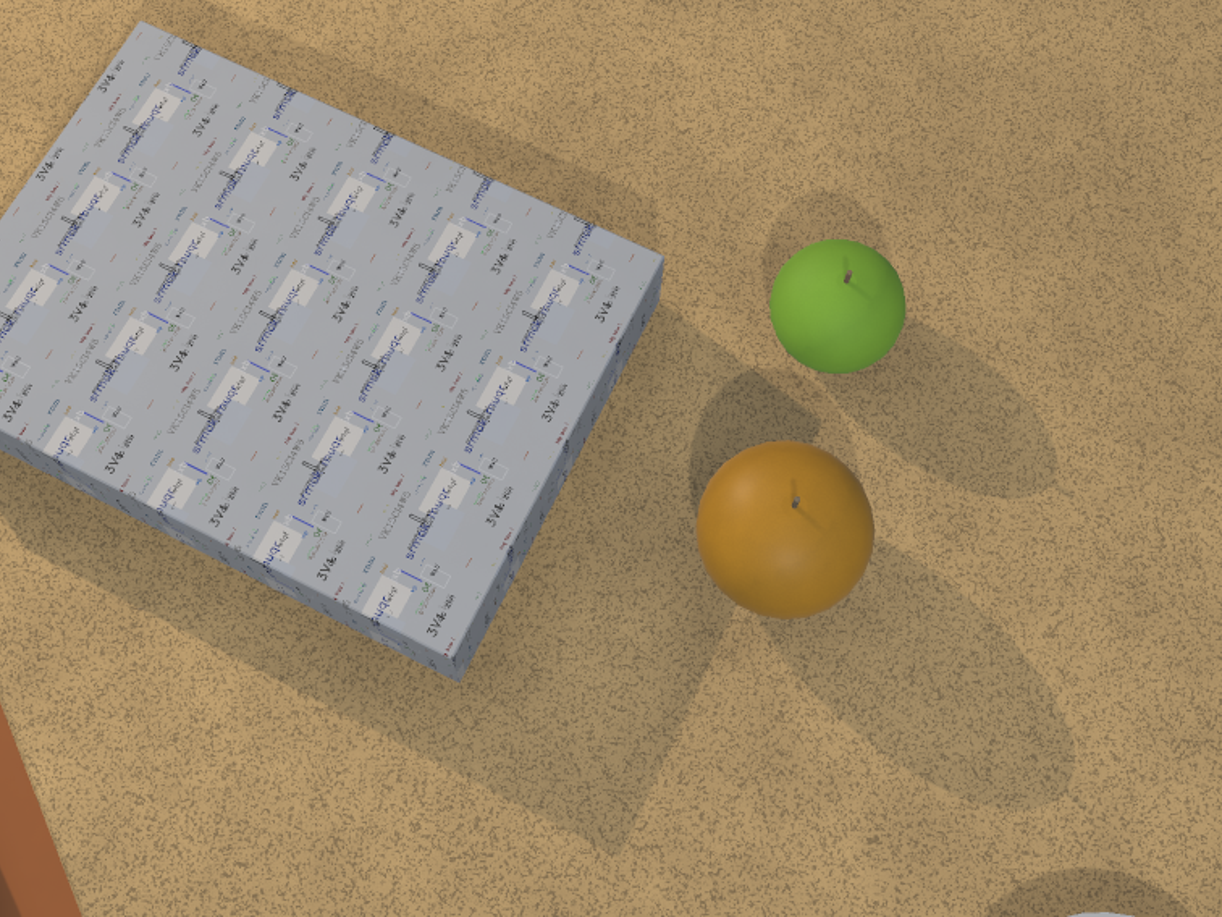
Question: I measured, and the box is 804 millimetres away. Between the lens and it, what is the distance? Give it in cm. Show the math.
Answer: Distance = 80.4 cm (your figure)
There's nothing to calculate: the depth is 80.4 cm.
